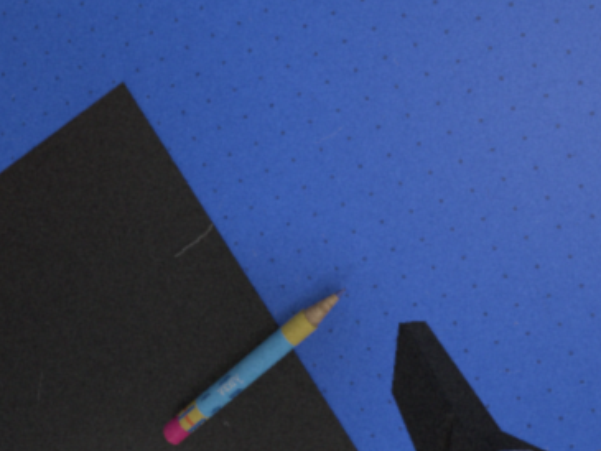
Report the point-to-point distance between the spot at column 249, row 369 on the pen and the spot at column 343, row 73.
about 0.121 meters
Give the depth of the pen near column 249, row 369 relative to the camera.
about 0.225 meters
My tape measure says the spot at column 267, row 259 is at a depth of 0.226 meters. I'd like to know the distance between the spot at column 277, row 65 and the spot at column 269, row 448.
about 0.157 meters
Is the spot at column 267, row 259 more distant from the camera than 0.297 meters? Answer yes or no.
no
